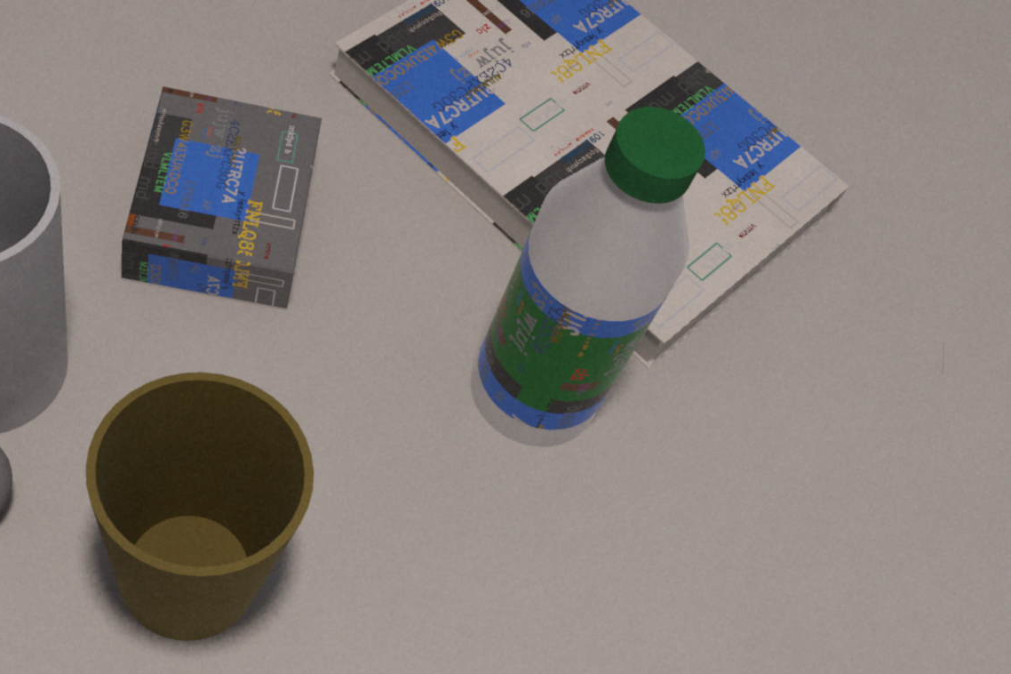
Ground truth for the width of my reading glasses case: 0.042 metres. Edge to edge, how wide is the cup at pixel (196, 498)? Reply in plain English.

It's about 0.071 metres across.

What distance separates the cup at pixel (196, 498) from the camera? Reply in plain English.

I'd estimate 0.518 metres.

